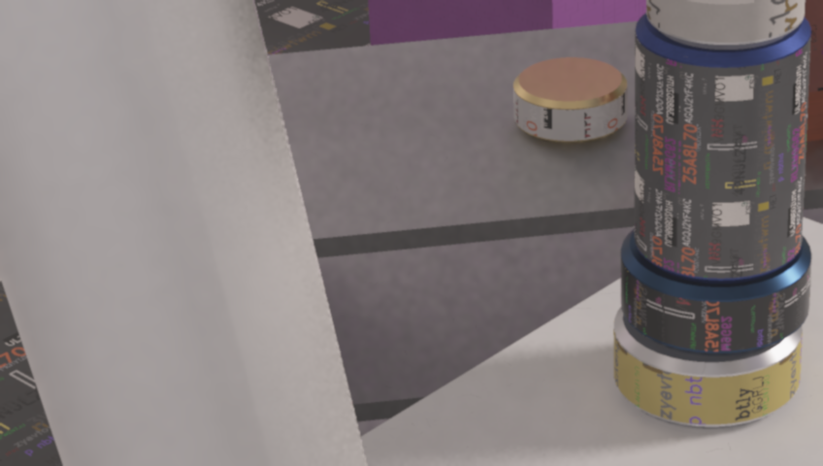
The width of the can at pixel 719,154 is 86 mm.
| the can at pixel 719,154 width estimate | 86 mm |
